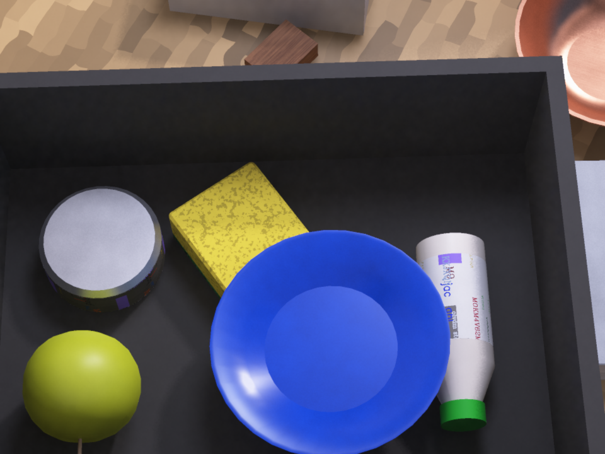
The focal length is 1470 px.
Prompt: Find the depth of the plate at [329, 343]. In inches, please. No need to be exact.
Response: 38

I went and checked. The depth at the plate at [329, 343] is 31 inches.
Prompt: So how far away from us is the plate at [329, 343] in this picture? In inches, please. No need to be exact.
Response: 31

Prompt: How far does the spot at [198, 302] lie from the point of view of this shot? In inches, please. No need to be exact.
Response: 33

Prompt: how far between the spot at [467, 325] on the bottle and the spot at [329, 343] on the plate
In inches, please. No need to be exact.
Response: 3

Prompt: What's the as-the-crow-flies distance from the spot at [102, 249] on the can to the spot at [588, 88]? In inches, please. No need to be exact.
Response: 12

